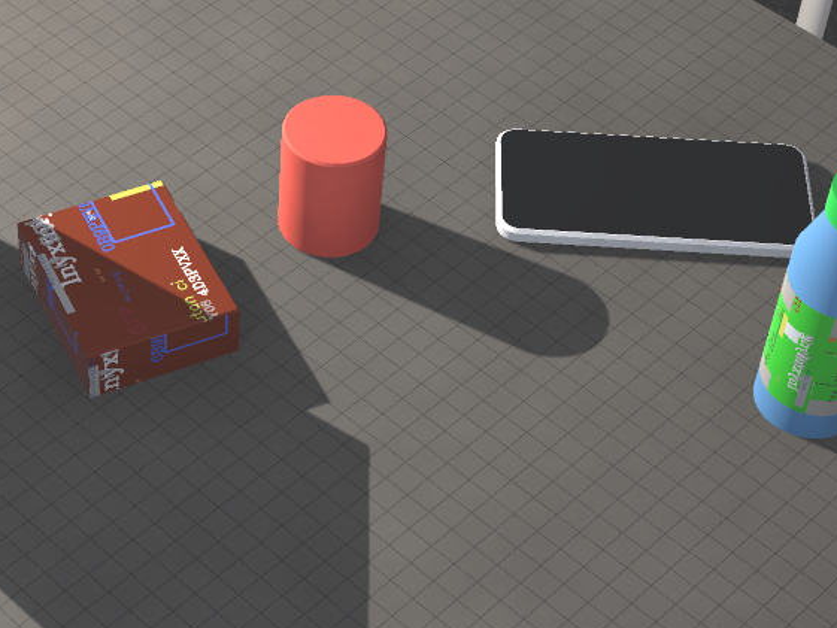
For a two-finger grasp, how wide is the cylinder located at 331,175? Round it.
4 centimetres.
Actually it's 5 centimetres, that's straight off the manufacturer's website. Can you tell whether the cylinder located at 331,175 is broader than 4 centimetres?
Yes.
